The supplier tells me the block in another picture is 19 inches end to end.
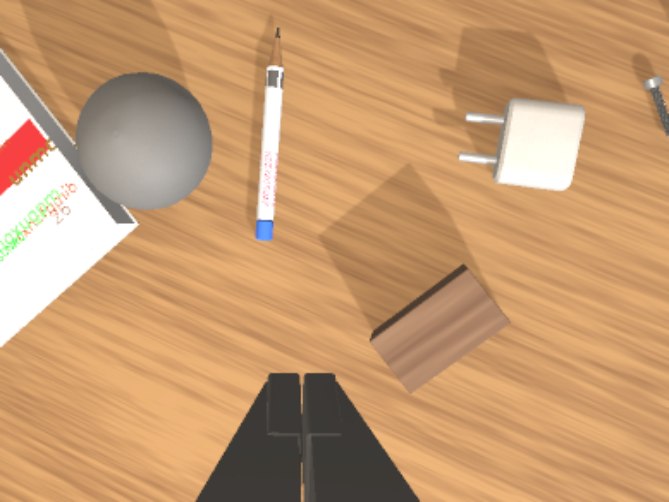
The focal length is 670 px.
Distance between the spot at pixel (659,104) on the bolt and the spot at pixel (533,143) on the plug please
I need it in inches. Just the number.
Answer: 2.5
